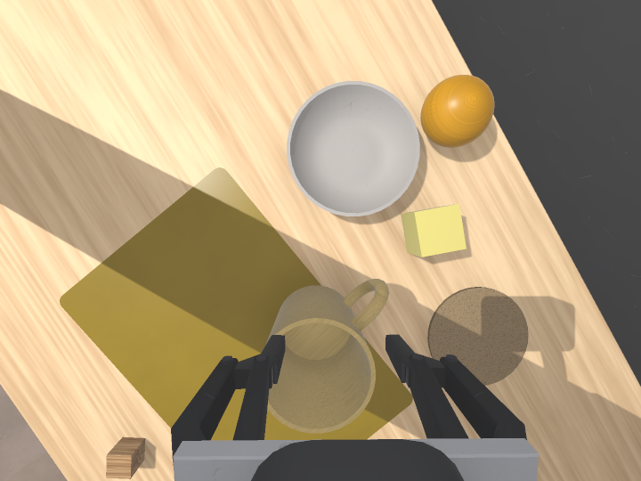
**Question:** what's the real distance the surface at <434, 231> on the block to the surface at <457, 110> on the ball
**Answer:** 0.094 metres

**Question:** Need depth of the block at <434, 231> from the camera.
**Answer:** 0.243 metres

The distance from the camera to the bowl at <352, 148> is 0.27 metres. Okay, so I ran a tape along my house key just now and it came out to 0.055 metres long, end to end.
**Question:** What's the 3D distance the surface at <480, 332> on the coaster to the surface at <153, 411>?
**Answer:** 0.326 metres

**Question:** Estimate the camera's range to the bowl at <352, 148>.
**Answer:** 0.27 metres

